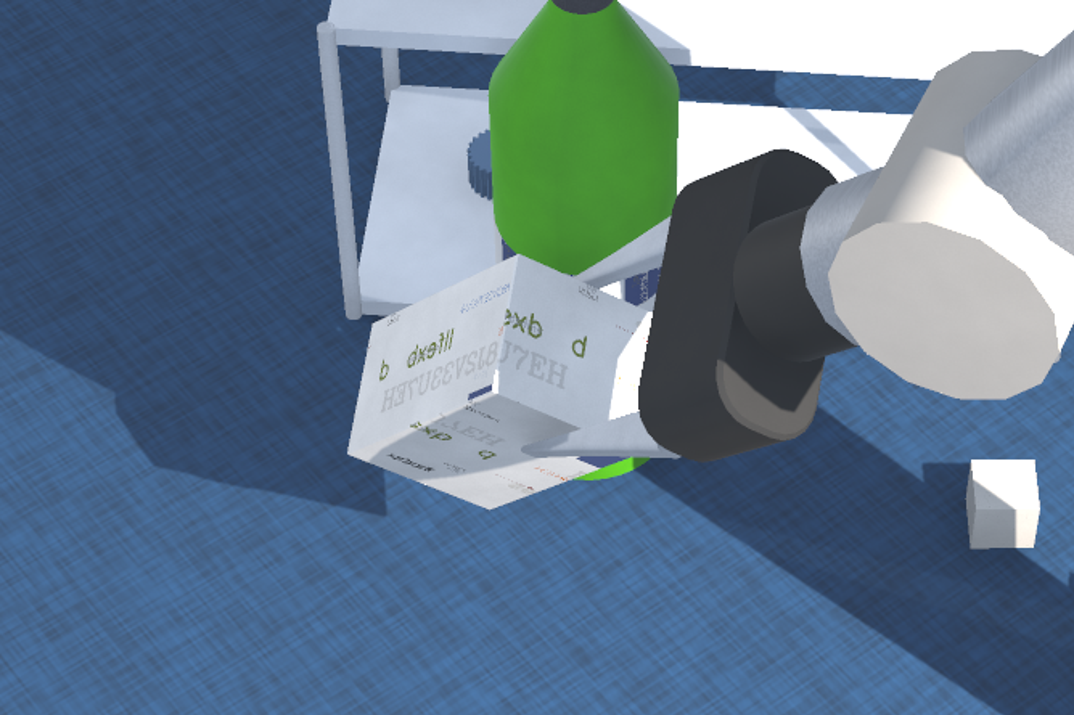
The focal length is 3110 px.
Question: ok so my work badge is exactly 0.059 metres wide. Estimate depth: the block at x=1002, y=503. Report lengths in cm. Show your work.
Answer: Real span ≈ 3.5 cm
Endpoints: (967, 503), (1037, 503)
Span in the image = 1037 - 967 = 70 px
Depth = focal length × real span / span in the image = 3110 × 3.5 / 70 = 155.5 cm
